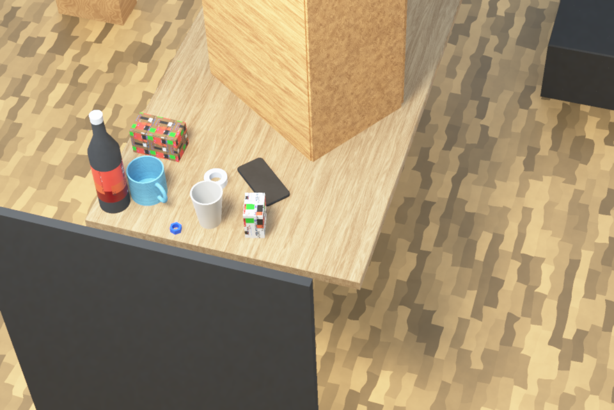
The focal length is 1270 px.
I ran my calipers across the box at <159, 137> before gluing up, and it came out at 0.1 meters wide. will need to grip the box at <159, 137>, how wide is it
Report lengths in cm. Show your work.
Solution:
Actual span = 10.0 cm (your figure)
There's nothing to calculate: the width is 10.0 cm.
